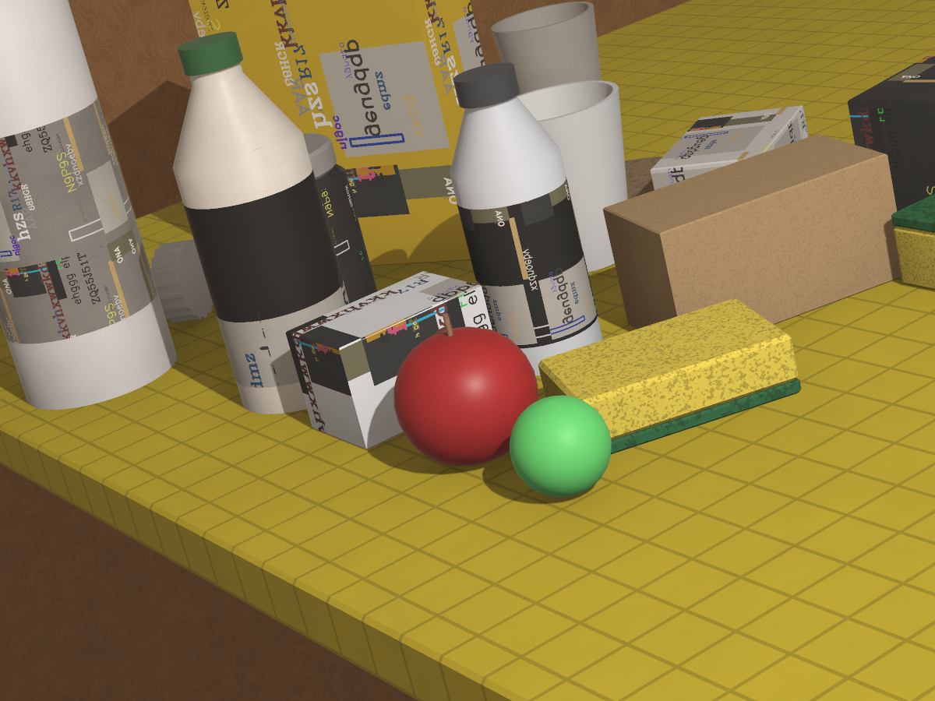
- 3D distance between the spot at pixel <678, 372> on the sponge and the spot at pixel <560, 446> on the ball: 8 cm.
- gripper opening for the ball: 4 cm.
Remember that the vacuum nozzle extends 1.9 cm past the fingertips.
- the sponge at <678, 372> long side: 10 cm.
